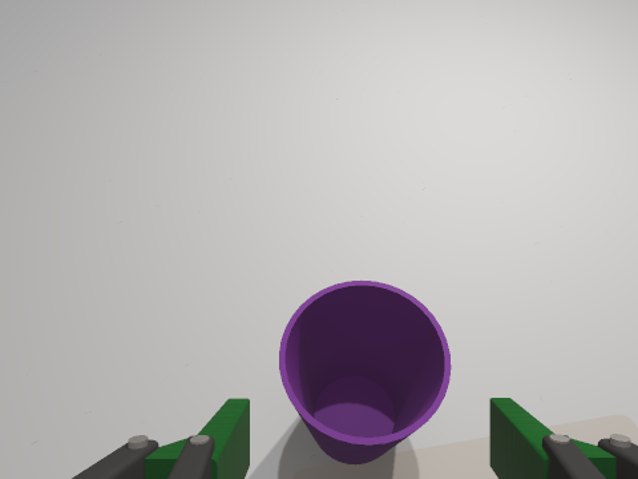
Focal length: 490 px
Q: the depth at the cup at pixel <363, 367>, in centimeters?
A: Roughly 32.4 cm from the viewpoint.
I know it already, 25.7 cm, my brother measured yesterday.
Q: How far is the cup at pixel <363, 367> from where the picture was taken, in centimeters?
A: Based on your figure, 25.7 cm.
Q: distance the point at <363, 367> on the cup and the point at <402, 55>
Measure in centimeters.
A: 30.4 cm
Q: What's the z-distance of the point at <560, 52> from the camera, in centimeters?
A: Depth: 44.6 cm.
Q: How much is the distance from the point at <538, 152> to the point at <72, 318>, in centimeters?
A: I get 34 cm.
